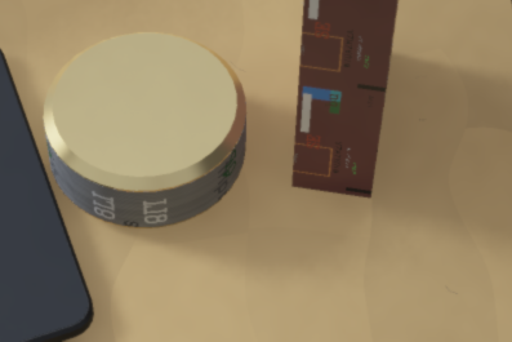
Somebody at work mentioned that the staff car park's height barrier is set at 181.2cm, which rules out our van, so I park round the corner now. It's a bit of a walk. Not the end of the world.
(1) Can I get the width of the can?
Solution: About 8.2cm.
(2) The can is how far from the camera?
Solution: About 59.2cm.
